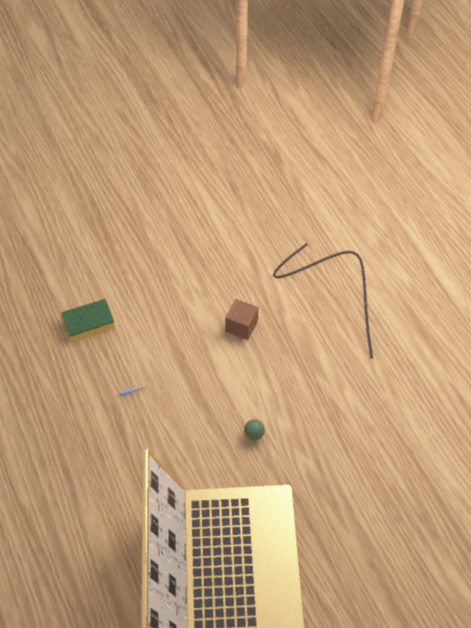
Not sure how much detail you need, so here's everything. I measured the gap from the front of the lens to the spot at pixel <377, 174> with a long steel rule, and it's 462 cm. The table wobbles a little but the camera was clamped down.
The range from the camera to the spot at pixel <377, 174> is 462 cm.
